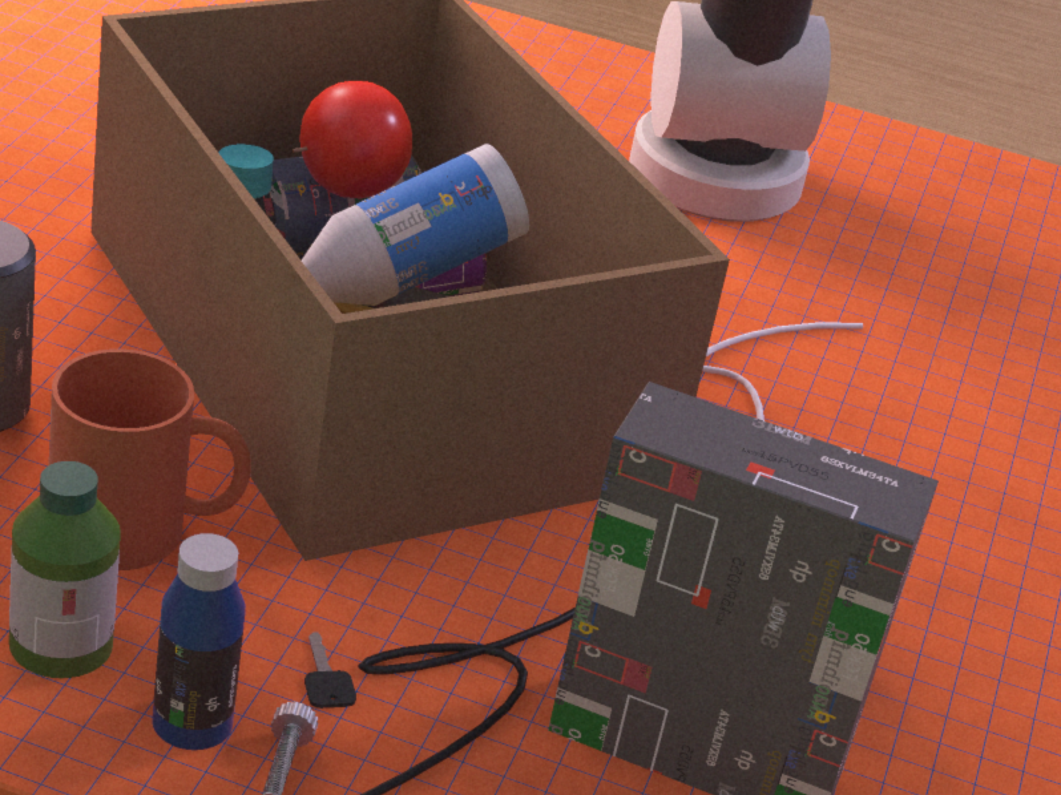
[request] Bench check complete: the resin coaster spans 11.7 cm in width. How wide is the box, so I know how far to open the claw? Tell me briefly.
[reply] Just about 15.5 cm.
